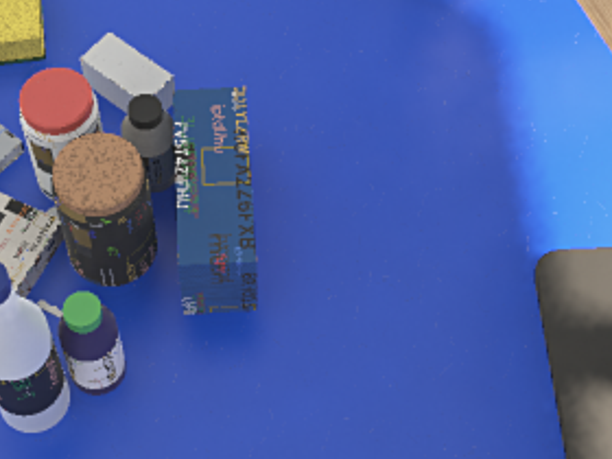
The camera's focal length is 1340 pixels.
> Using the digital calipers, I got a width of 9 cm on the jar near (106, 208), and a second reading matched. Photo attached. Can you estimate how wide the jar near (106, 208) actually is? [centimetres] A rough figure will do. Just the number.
9
